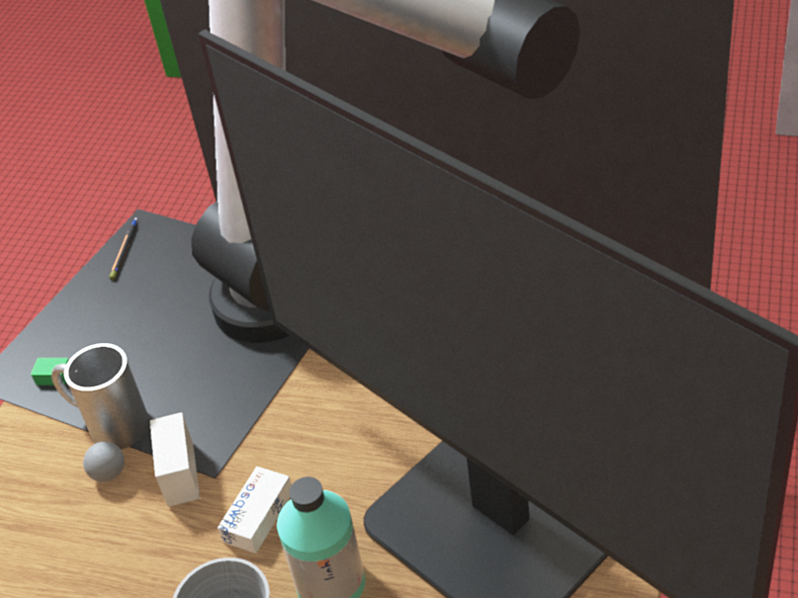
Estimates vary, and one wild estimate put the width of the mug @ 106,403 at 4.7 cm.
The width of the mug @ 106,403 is 6.5 cm.
